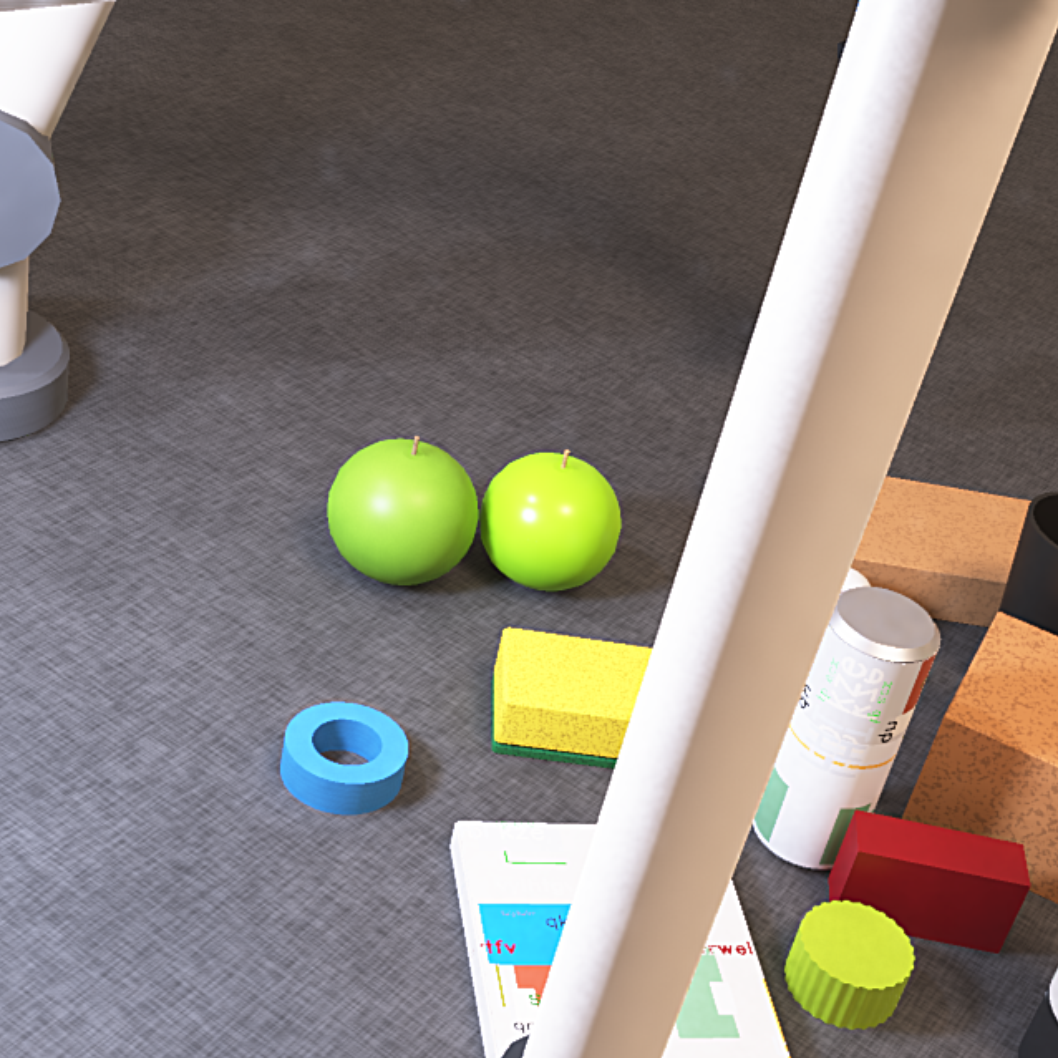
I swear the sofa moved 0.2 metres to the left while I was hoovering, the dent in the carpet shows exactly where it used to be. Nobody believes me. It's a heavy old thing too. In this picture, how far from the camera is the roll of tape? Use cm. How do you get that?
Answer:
Actual span: about 5.4 cm
Endpoints: (284, 746), (403, 770)
Span in the image = sqrt((403 - 284)^2 + (770 - 746)^2) = 121 px
Focal length: about 1860 px
Distance from the camera = focal length * actual span / span in the image = 1860 * 5.4 / 121 = 83.0 cm
